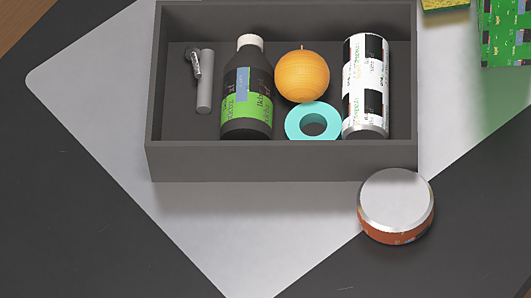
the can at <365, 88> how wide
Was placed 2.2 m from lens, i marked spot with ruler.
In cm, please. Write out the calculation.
Depth = 220.0 cm (as stated)
Opposite edges: (342, 86), (388, 86)
Span in the image = 388 - 342 = 46 px
Focal length: about 1970 px
Actual span = depth * span in the image / focal length = 220.0 * 46 / 1970 = 5.1 cm
